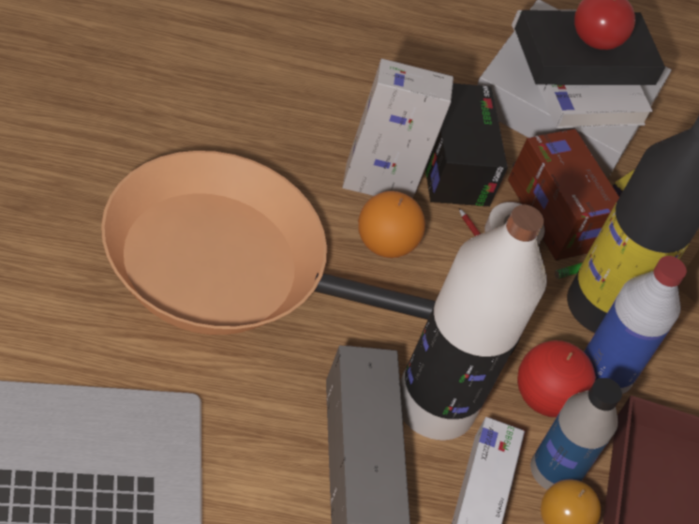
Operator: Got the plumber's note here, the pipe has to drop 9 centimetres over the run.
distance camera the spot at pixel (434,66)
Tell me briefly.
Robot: Approximately 191 centimetres.
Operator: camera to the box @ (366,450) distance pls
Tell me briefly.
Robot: Approximately 146 centimetres.
